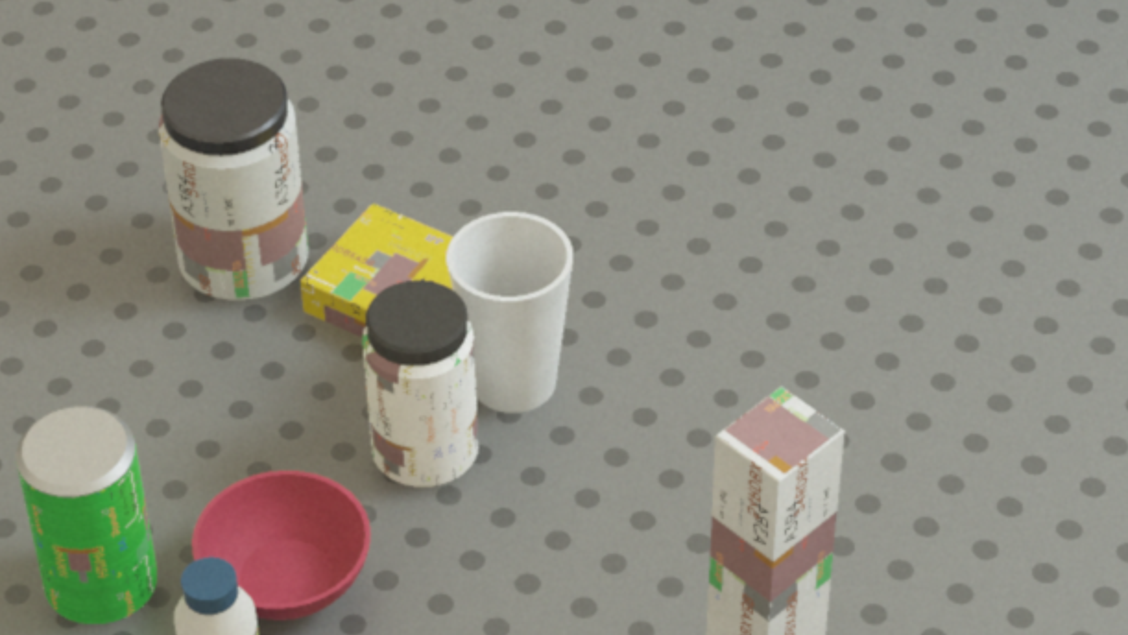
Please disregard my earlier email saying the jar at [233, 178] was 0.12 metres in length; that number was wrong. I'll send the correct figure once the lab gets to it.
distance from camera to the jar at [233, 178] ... 1.77 metres
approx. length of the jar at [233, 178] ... 0.15 metres
